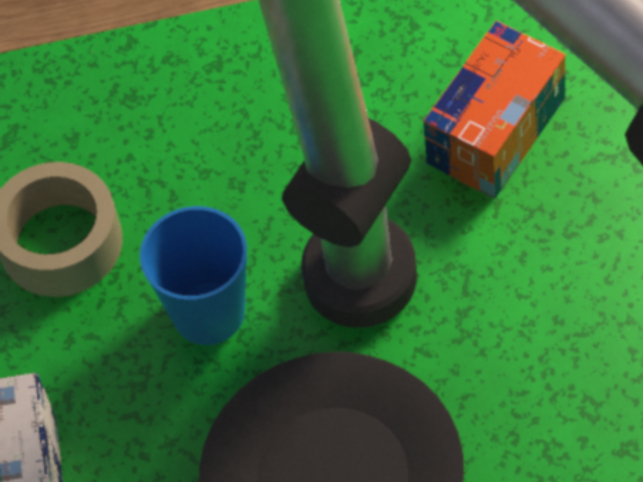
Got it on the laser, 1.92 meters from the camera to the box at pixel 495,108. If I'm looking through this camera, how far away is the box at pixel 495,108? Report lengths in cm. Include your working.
Distance from the camera = 192.0 cm (from the question)
There's nothing to calculate: the depth is 192.0 cm.
